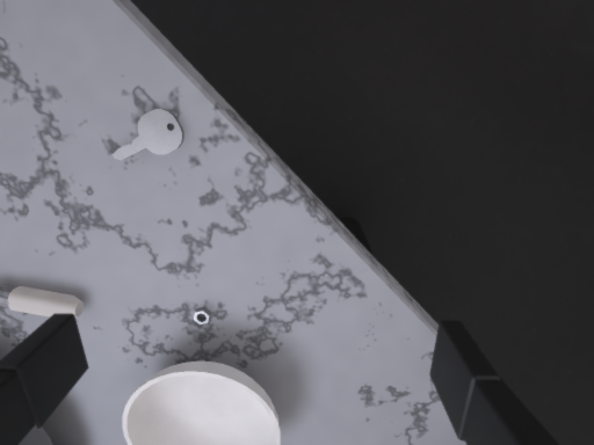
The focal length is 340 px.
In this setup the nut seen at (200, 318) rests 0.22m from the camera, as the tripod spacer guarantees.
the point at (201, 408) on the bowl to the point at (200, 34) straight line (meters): 0.81
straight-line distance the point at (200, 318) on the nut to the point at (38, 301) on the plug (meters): 0.1
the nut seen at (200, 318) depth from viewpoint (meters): 0.22
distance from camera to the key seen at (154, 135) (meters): 0.18
